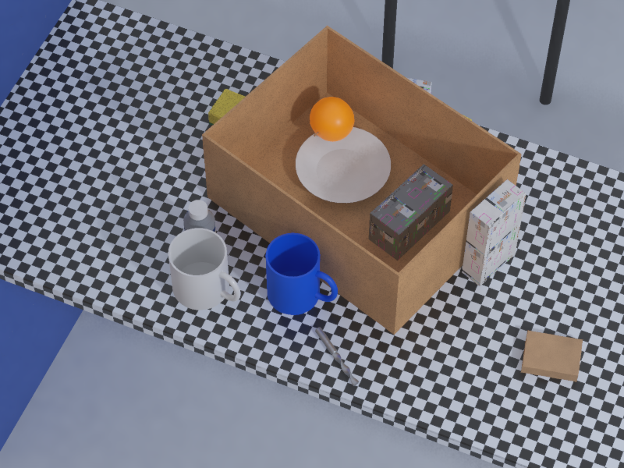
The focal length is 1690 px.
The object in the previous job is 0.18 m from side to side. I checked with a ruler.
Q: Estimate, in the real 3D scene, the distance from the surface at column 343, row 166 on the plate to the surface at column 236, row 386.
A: 0.86 m
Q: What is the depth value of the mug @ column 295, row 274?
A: 2.71 m
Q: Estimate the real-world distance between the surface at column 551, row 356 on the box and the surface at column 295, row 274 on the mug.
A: 0.43 m
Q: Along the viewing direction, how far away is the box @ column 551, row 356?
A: 2.61 m
